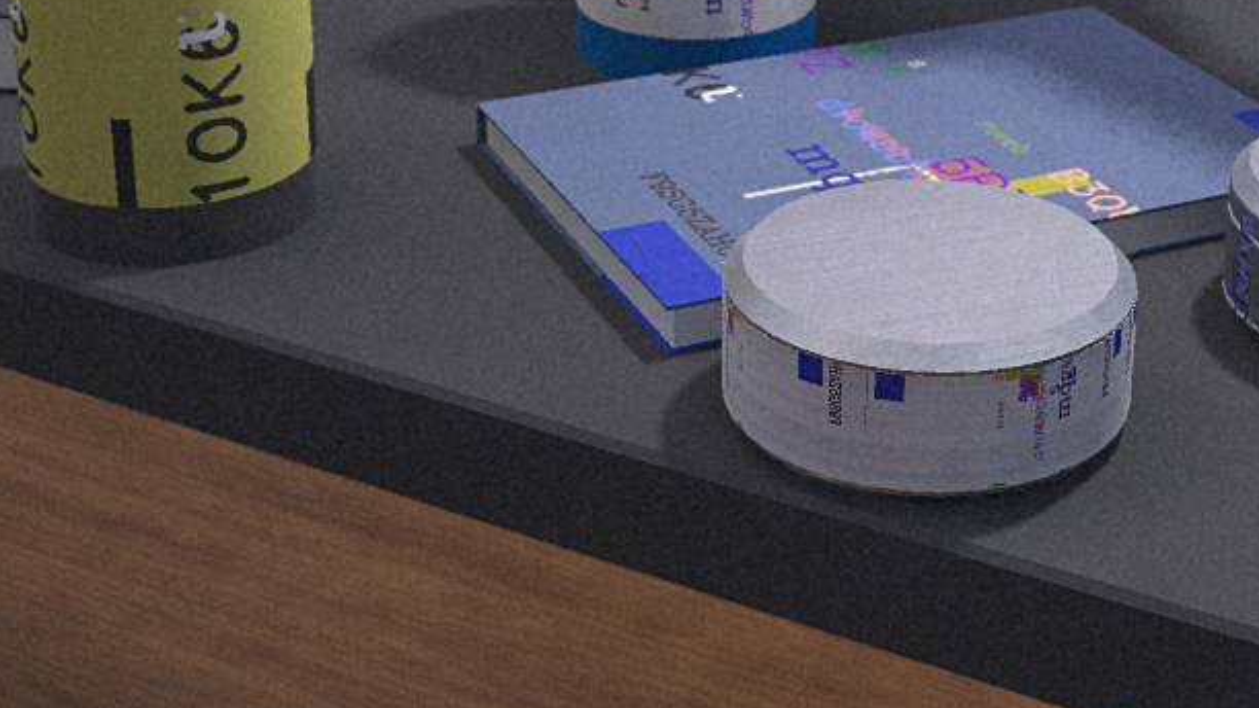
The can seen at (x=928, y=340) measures 0.081 m across.
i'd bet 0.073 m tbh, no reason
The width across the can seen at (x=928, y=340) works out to 0.081 m.
